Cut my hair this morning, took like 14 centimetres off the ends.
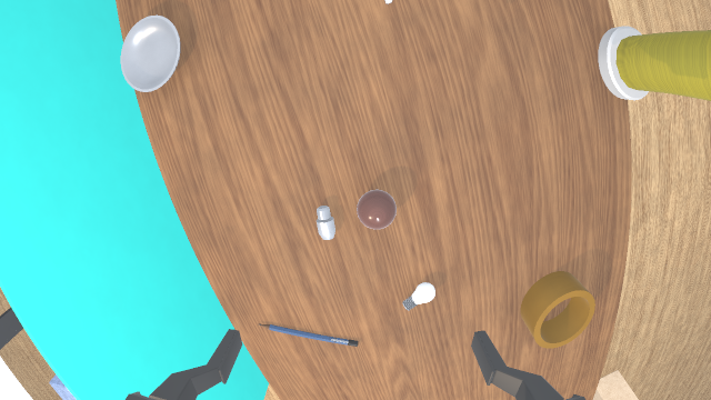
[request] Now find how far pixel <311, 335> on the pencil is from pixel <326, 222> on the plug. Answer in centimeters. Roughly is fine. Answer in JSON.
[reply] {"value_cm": 17}
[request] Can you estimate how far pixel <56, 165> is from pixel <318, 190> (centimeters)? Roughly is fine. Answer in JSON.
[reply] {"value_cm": 55}
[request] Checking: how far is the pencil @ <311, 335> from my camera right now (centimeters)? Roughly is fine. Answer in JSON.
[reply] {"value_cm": 40}
